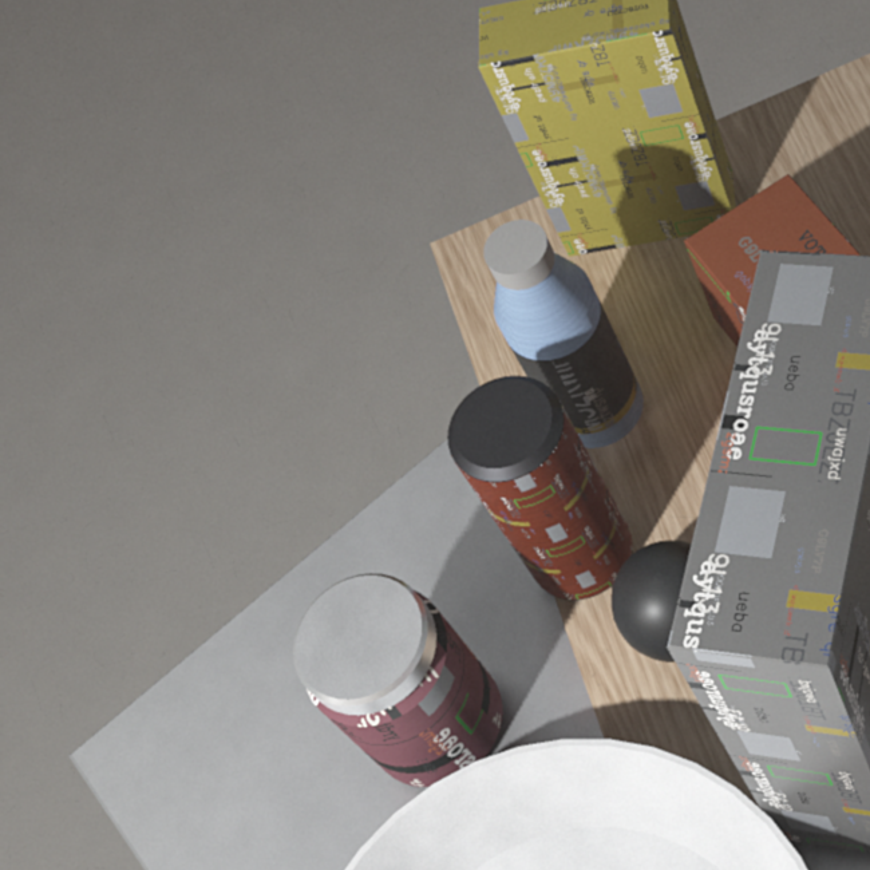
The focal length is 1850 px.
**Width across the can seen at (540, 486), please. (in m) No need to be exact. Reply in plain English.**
Maybe 0.05 m.

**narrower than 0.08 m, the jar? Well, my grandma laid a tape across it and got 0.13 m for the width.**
No.

